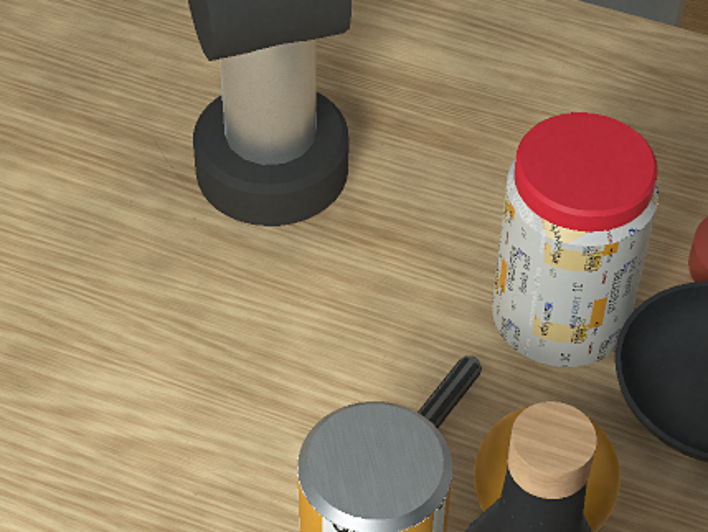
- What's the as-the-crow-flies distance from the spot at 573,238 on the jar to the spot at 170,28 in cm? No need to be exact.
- 36 centimetres
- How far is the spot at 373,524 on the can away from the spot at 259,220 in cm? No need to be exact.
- 29 centimetres
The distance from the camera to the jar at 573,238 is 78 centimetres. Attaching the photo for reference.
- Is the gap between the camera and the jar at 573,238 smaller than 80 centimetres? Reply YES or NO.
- YES
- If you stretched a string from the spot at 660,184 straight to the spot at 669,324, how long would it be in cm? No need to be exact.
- 11 centimetres
